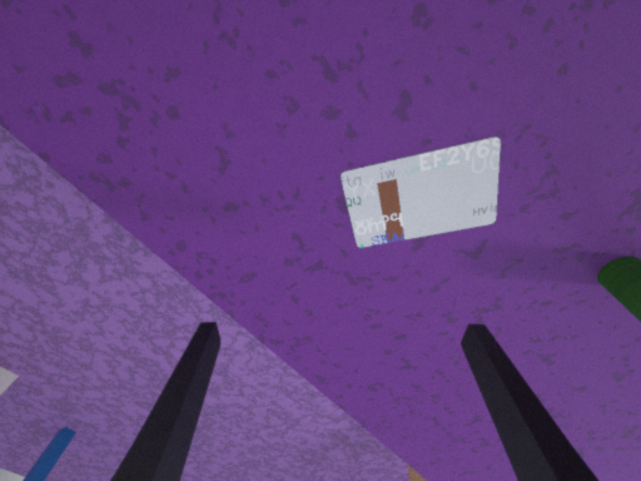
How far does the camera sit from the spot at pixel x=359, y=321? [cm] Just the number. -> 24.3
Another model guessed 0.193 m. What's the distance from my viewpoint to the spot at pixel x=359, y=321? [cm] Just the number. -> 24.3
